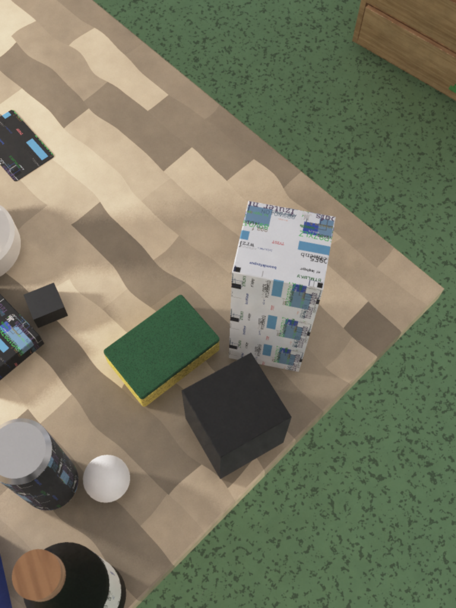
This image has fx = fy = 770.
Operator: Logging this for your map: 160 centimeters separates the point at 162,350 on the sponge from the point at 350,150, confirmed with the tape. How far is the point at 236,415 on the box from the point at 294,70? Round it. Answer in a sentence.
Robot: The vector from the point at 236,415 on the box to the point at 294,70 has a length of 190 centimeters.
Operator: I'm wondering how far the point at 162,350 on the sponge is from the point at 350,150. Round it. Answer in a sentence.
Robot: The 3D distance between the point at 162,350 on the sponge and the point at 350,150 comes to 160 centimeters.
